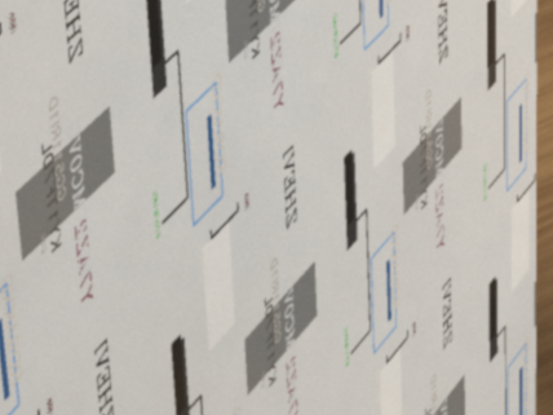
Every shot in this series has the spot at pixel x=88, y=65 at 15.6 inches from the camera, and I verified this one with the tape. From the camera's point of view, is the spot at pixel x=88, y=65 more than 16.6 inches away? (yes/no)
no
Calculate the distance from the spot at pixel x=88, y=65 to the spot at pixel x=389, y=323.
5.2 inches
